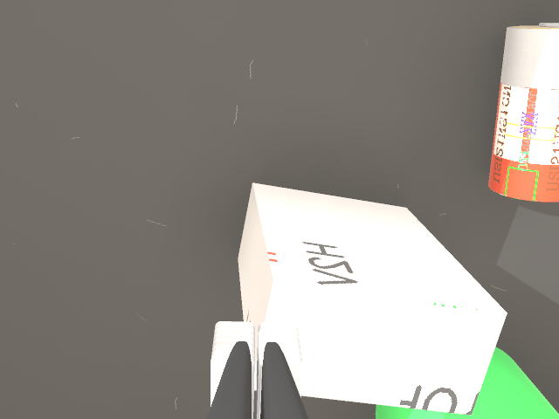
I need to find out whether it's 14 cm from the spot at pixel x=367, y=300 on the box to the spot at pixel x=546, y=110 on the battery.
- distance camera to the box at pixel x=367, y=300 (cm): 15.9
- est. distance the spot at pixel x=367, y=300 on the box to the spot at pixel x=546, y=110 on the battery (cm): 10.5
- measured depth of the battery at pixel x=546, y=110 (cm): 21.1
